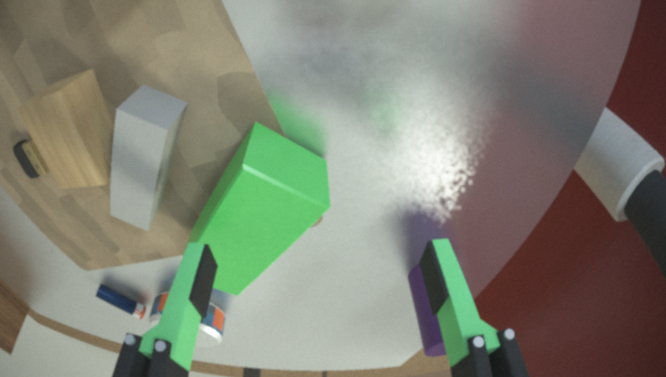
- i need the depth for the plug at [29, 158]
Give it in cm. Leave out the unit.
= 13.7
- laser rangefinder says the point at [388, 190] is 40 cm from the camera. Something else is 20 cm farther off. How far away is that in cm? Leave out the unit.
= 60
